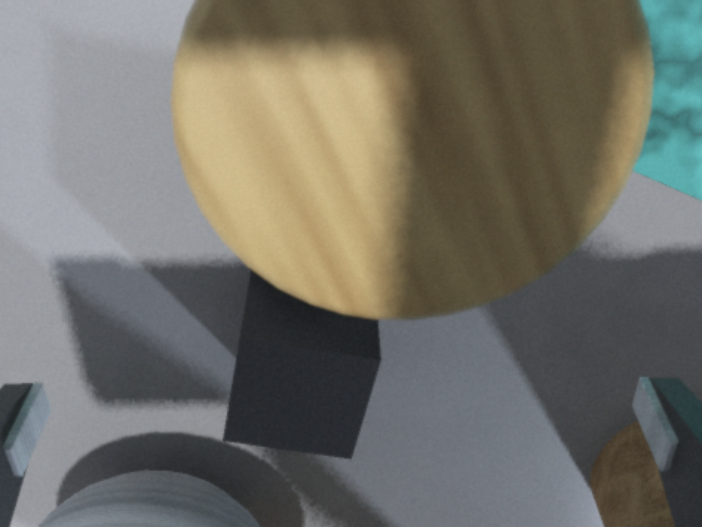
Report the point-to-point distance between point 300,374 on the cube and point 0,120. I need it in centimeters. 7.2 cm
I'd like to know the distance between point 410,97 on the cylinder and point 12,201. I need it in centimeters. 12.4 cm
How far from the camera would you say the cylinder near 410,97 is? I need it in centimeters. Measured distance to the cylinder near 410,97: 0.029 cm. I think there's been a mix-up: it looks like 5.2 cm, not 0.029 cm.
